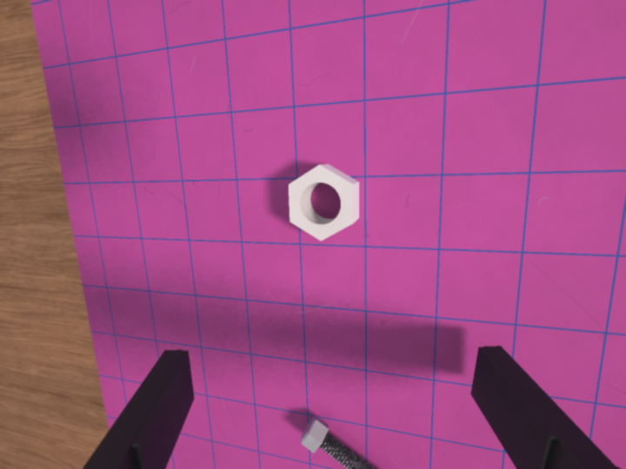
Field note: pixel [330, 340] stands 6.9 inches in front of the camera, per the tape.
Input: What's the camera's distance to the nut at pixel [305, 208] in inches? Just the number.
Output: 6.1
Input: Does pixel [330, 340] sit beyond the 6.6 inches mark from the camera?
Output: yes
